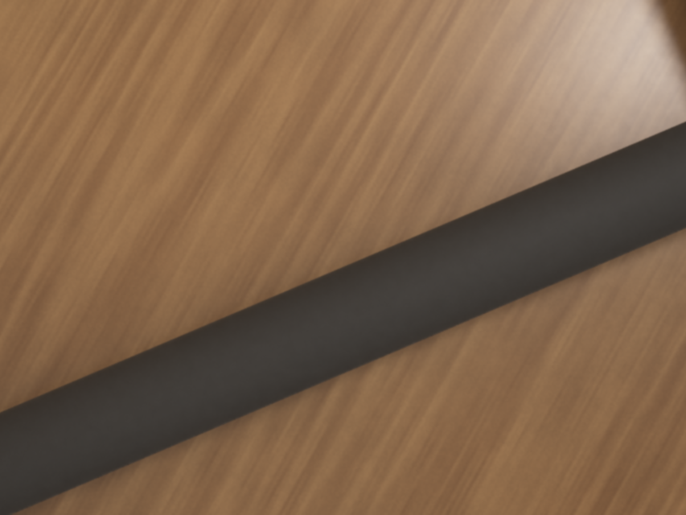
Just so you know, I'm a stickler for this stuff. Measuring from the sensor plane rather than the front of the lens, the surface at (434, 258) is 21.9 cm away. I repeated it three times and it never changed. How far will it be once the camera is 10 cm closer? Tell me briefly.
Going by the figure you gave, it's 11.9 cm.
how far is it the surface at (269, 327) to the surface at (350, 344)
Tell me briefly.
It comes to 2.2 cm.
